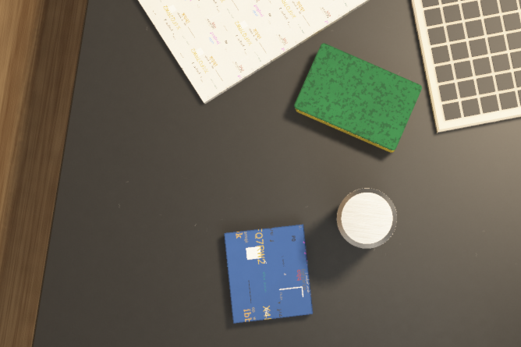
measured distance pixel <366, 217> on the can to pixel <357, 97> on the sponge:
15.1 cm
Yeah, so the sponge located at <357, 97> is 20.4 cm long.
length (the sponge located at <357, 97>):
20.4 cm
